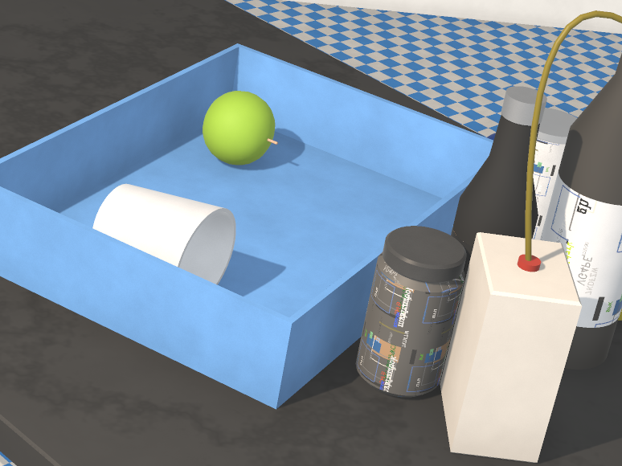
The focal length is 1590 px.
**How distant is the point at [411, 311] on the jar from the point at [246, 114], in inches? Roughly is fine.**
14 inches.

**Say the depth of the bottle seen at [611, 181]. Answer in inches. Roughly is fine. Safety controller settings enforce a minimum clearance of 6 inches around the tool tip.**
47 inches.

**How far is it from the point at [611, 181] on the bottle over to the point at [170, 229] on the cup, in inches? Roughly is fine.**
13 inches.

